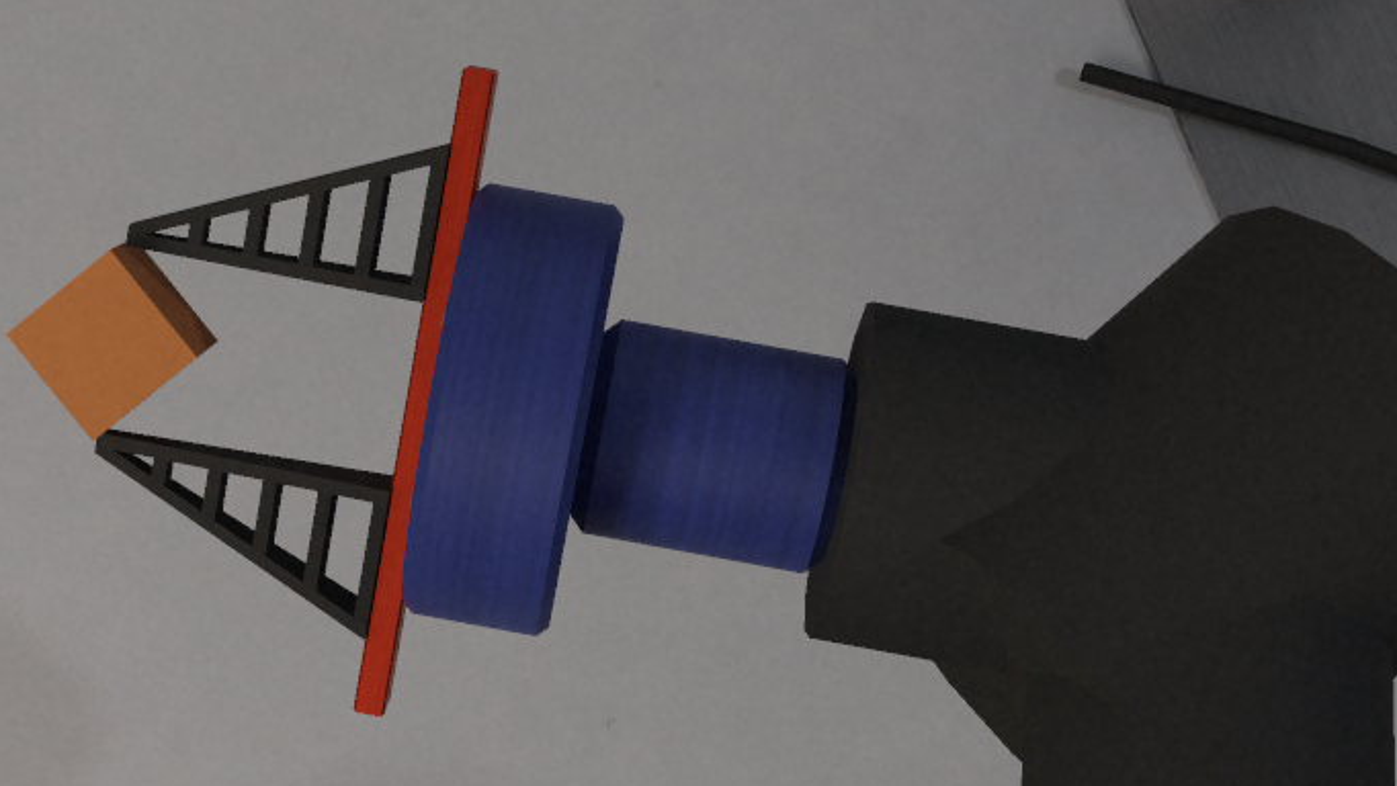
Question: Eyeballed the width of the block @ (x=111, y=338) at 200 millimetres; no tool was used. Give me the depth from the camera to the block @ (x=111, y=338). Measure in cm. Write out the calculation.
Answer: True size ≈ 3.1 cm
Edges: (49, 388), (173, 287)
Apparent size = √((173 - 49)² + (388 - 287)²) = 160 px
Focal length ≈ 2890 px
Depth = focal length × true size / apparent size = 2890 × 3.1 / 160 = 56.0 cm
